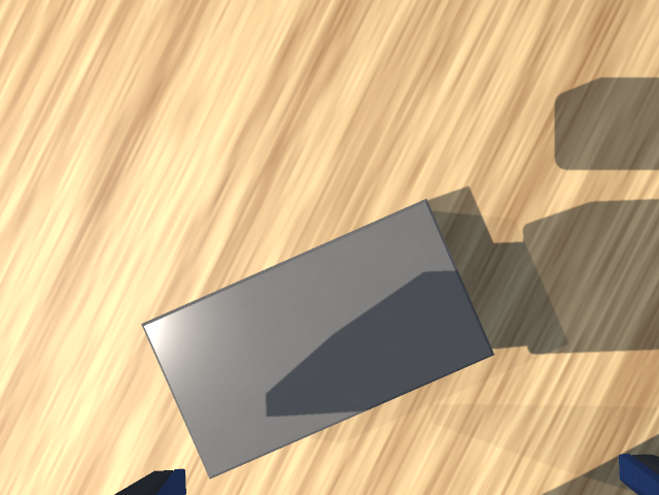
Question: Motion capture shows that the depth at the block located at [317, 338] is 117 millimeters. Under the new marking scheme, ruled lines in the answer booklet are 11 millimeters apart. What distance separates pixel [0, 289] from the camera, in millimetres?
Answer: The depth is 152 mm.

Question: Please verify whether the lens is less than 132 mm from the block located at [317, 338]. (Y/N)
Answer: Y.

